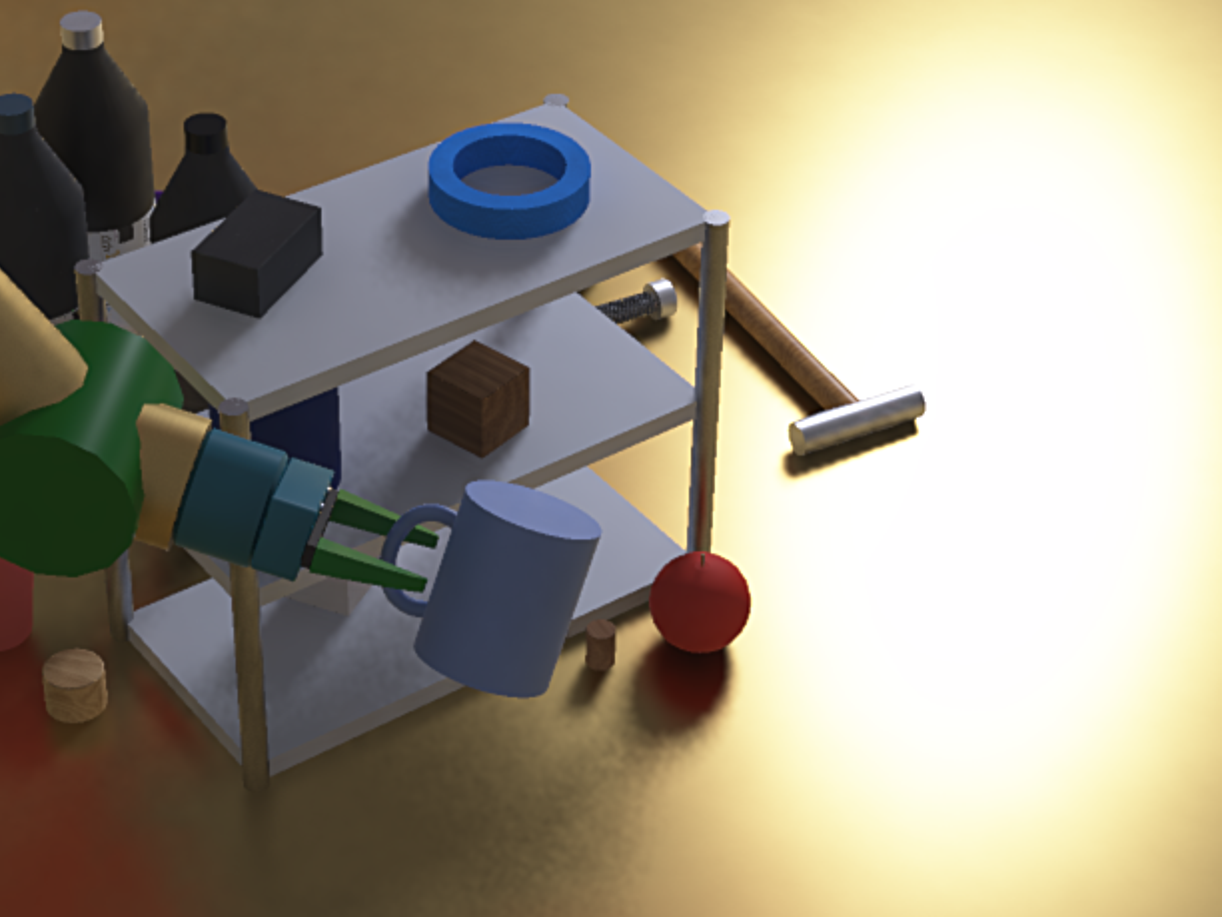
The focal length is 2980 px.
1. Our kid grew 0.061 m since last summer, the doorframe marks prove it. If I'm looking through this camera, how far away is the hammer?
2.3 m.
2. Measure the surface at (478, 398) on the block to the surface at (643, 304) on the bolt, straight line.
0.5 m.
